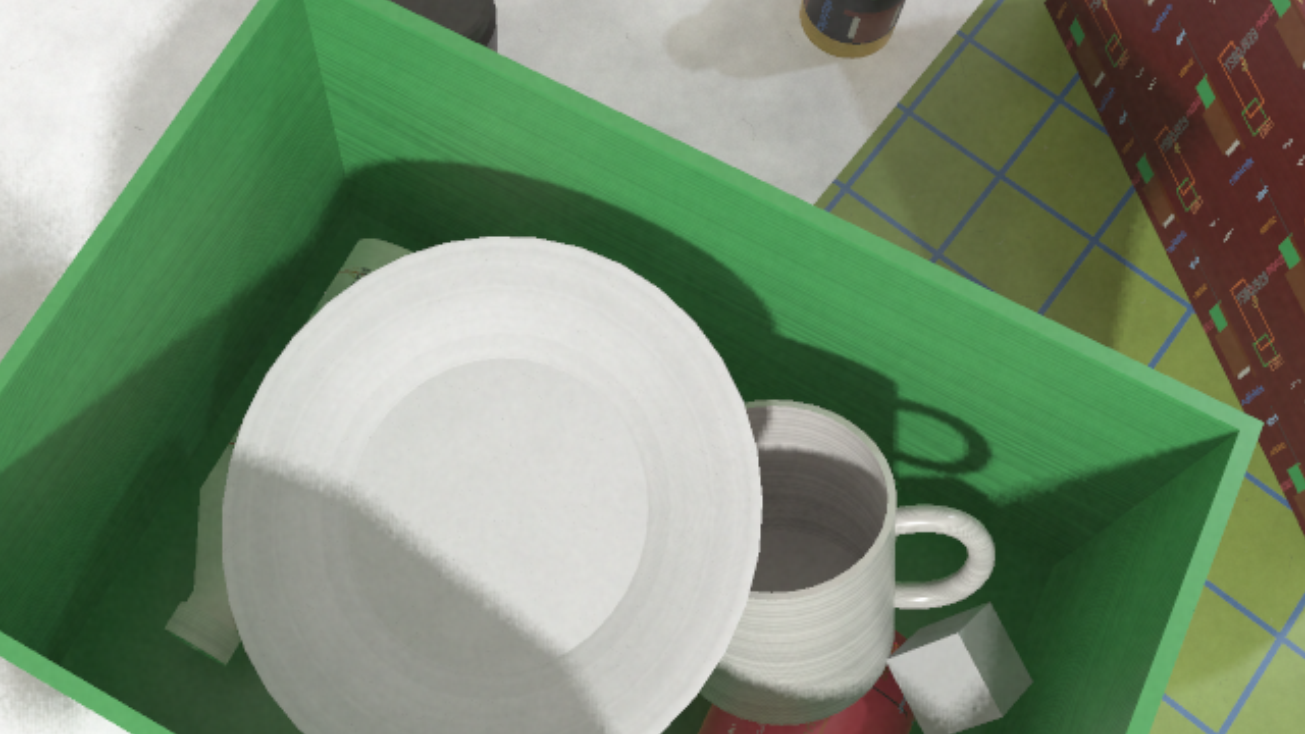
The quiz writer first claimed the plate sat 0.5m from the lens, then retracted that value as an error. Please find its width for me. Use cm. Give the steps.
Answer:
Depth ≈ 60.0 cm
Opposite edges: (292, 719), (691, 320)
Size in pixels = √((691 − 292)² + (719 − 320)²) = 564 px
Focal length ≈ 1670 px
True size = depth × size in pixels / focal length = 60.0 × 564 / 1670 = 20.3 cm
